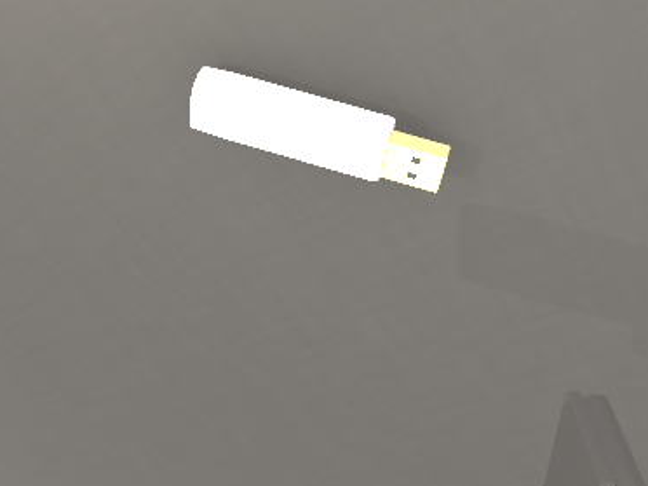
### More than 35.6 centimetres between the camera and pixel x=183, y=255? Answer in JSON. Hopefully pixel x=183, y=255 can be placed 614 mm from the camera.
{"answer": false}

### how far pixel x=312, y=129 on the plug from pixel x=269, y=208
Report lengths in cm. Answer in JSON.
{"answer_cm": 3.2}

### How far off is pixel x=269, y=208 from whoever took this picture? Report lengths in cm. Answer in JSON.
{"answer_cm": 18.6}

